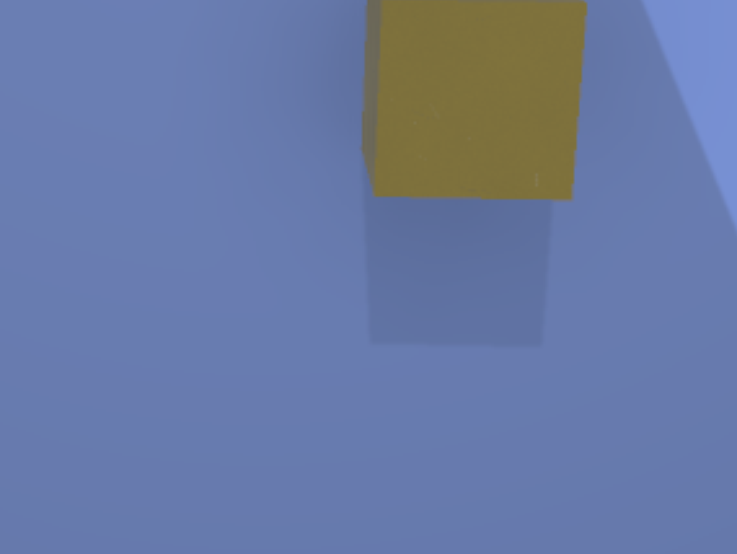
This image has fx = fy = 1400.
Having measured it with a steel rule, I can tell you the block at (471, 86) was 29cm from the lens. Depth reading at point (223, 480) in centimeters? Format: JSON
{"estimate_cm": 36}
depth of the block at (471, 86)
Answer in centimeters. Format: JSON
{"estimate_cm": 29}
